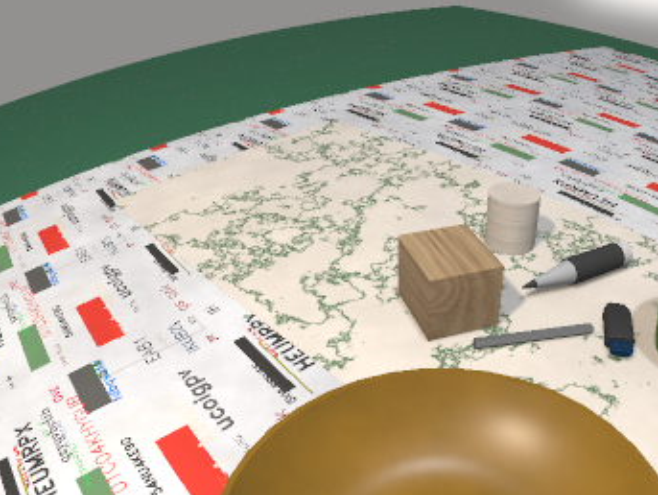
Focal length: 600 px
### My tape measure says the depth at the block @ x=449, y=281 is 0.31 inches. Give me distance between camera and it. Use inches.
About 12.7 inches, going by the photo. Is 0.31 inches a typo?

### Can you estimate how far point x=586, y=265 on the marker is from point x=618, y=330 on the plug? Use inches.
2.5 inches

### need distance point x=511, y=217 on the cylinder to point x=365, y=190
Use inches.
6.2 inches

